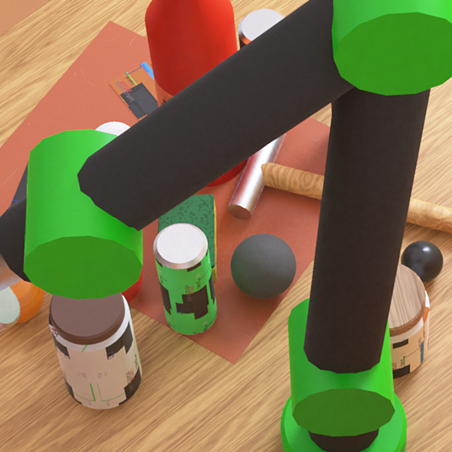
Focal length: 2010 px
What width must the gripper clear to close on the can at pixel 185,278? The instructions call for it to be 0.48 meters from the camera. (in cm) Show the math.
Distance from the camera ≈ 197.5 cm
Edge pixels: (159, 283), (211, 274)
Span in pixels = √((211 − 159)² + (283 − 274)²) = 53 px
Actual span = distance from the camera × span in pixels / focal length = 197.5 × 53 / 2010 = 5.2 cm
